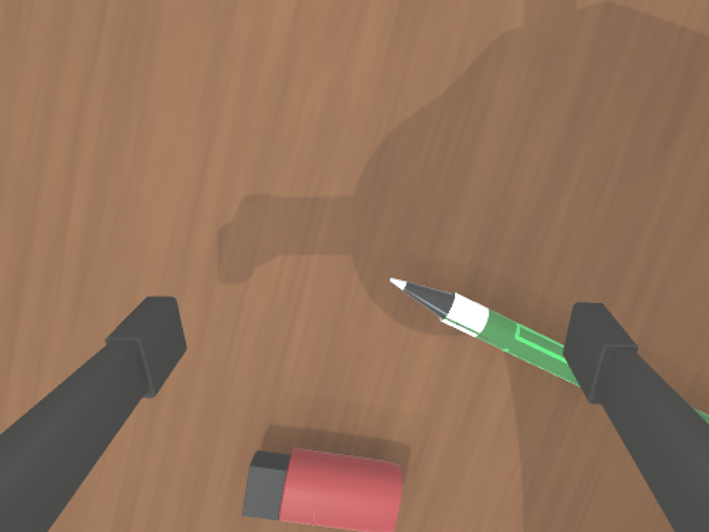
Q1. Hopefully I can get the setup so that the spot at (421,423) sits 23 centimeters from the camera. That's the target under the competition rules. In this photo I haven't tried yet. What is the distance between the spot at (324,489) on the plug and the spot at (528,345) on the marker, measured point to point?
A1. Around 8.4 centimeters, point to point.

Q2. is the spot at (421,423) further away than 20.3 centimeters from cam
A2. nope

